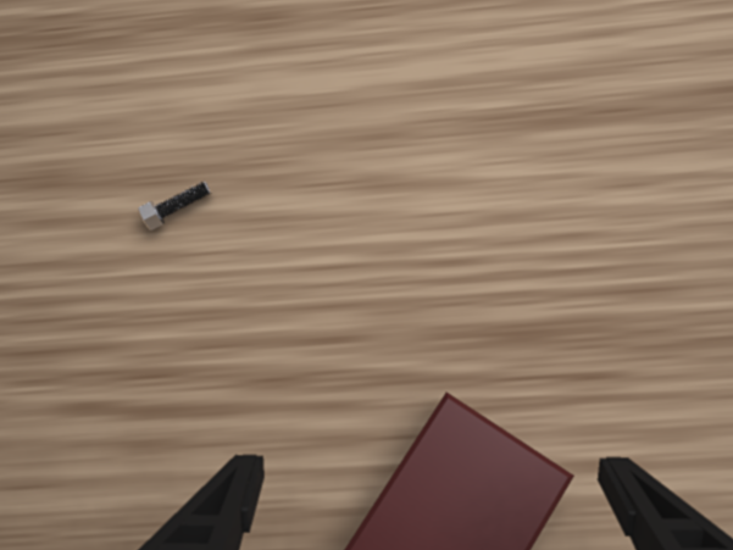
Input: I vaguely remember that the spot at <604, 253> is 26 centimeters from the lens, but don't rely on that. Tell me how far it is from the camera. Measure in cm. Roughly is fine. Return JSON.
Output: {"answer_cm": 21}
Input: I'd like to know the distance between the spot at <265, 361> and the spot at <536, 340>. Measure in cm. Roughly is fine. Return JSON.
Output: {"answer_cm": 8}
